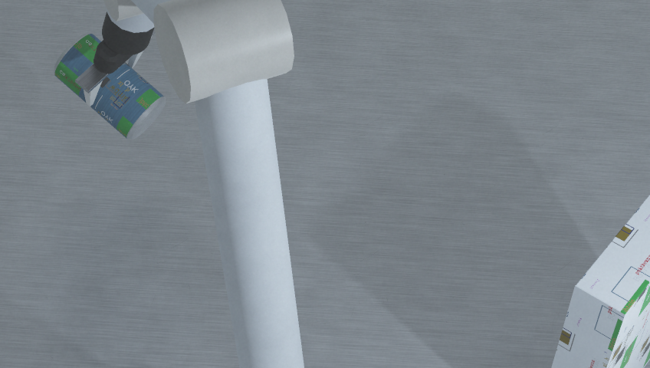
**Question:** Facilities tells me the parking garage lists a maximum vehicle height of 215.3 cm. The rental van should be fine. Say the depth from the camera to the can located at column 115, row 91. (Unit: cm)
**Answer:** 142.4

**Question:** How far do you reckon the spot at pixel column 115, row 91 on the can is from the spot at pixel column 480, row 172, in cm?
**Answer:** 48.7

